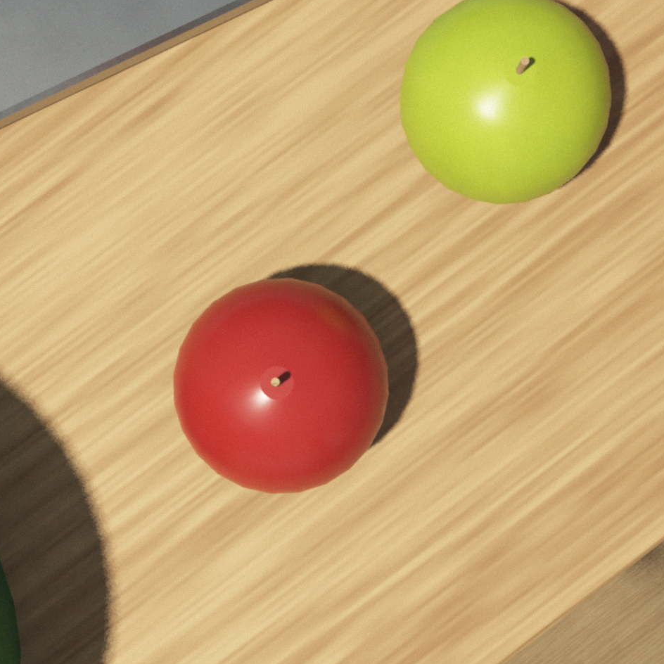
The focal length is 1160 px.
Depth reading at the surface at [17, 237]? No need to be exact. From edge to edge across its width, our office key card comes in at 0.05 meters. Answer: approximately 0.43 meters
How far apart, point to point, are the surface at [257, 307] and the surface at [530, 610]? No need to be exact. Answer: approximately 0.15 meters
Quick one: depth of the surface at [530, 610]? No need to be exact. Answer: approximately 0.42 meters
